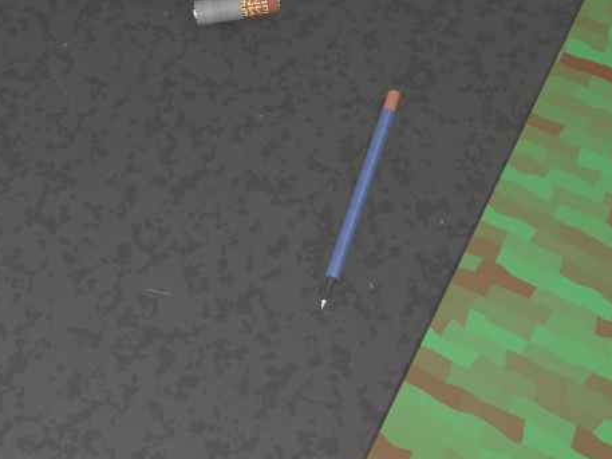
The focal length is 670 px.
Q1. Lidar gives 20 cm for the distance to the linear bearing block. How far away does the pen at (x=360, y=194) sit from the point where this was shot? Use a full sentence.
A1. In camera coordinates, the pen at (x=360, y=194) has a depth of 35.6 cm.

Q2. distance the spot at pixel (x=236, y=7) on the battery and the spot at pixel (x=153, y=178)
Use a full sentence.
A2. Measured in 3D, the distance from the spot at pixel (x=236, y=7) on the battery to the spot at pixel (x=153, y=178) is 11.5 cm.

